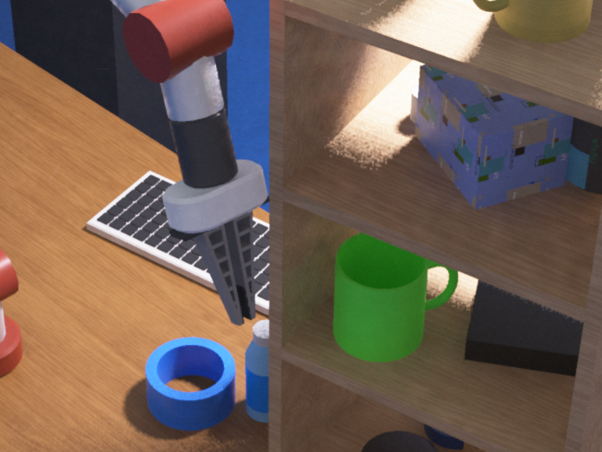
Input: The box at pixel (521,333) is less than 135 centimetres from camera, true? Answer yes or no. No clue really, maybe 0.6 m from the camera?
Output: no
